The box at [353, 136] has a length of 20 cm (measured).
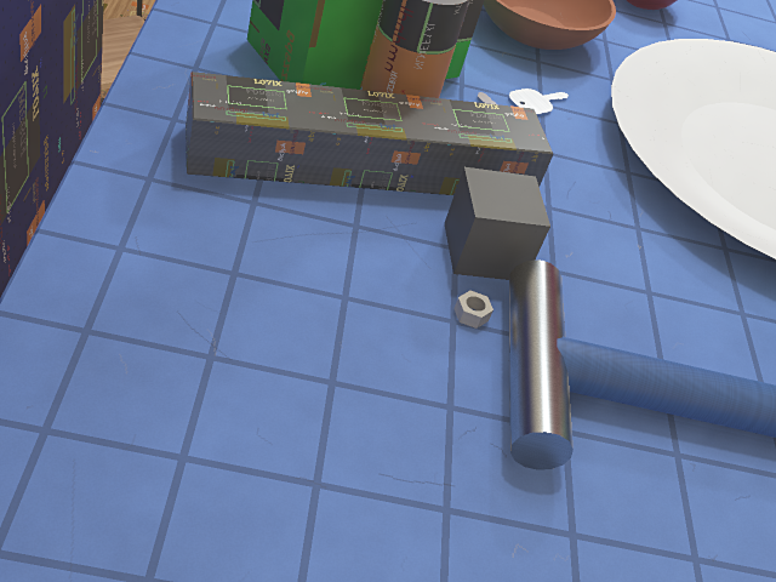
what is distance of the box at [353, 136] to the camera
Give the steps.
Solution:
Physical span ≈ 20.0 cm (from the question)
Edge pixels: (185, 122), (551, 159)
Span in the image = √((551 - 185)² + (159 - 122)²) = 368 px
Focal length ≈ 970 px
Depth = focal length · physical span / span in the image = 970 · 20.0 / 368 = 52.7 cm
